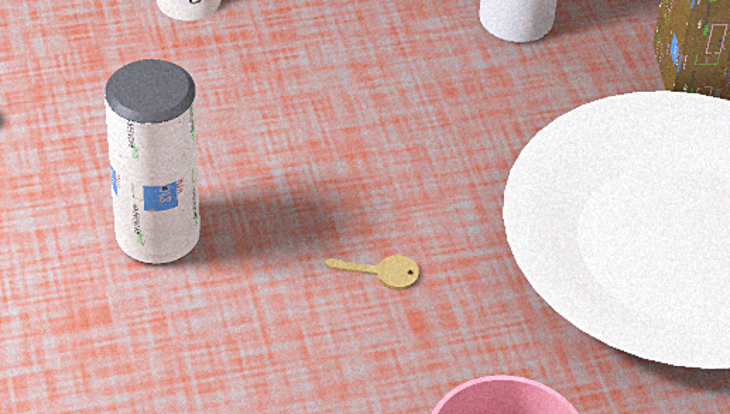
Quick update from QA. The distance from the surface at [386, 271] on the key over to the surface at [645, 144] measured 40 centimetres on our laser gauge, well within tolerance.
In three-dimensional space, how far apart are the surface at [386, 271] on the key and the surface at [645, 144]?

40 centimetres.

